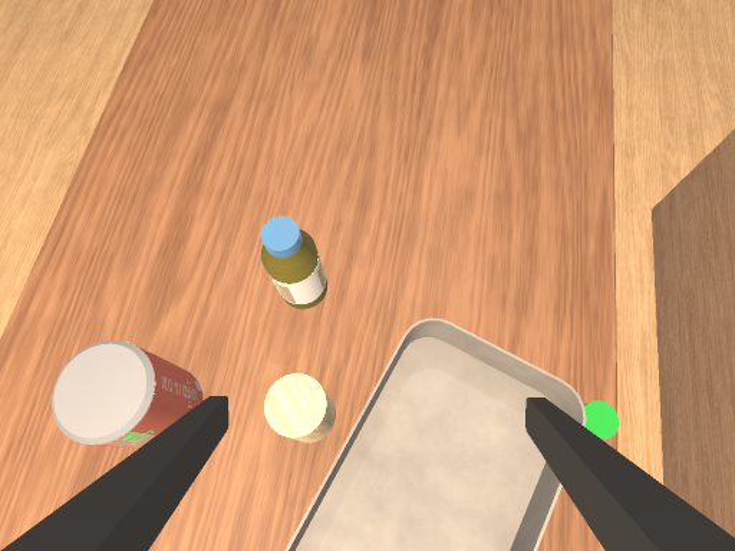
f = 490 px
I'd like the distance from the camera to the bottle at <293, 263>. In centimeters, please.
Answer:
39.2 cm
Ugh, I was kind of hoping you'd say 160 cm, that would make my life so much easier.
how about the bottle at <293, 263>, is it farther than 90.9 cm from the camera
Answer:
No
